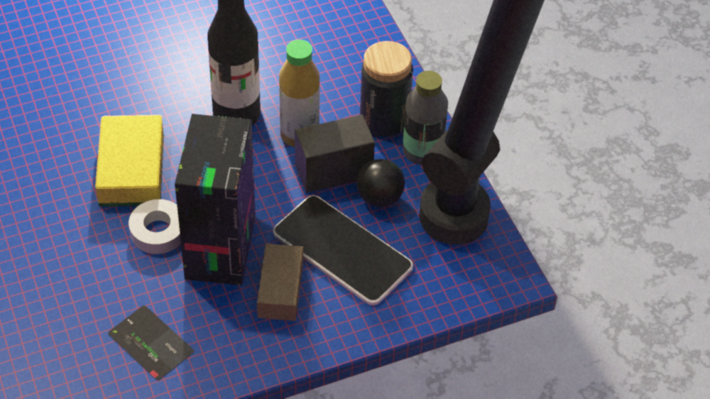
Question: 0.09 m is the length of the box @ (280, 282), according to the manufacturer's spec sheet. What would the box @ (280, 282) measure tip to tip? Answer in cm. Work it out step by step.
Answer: Physical size = 9.0 cm (from the question)
So the length is 9.0 cm.
